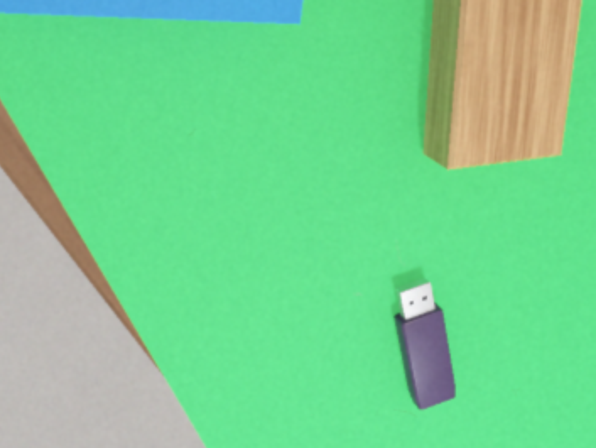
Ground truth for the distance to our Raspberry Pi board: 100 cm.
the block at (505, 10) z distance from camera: 30 cm
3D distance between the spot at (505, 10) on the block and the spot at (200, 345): 15 cm
